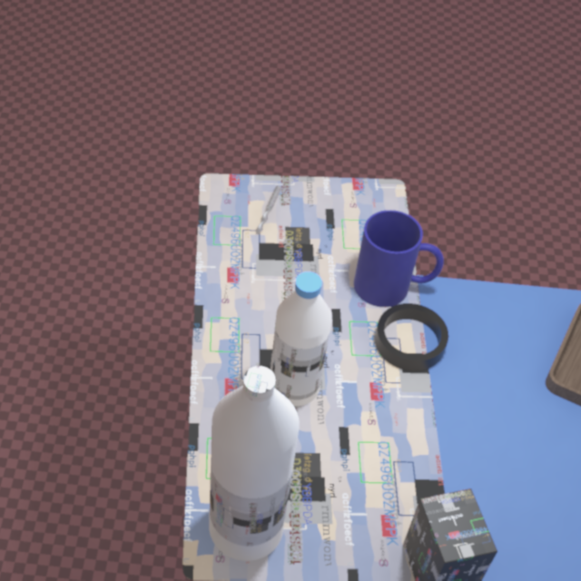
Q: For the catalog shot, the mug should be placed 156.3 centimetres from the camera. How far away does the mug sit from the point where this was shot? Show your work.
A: Actual size ≈ 11.4 cm
Edge pixels: (354, 281), (422, 233)
Size in pixels = √((422 − 354)² + (281 − 233)²) = 83 px
Focal length ≈ 1020 px
Distance = focal length × actual size ÷ size in pixels = 1020 × 11.4 ÷ 83 = 140.1 cm
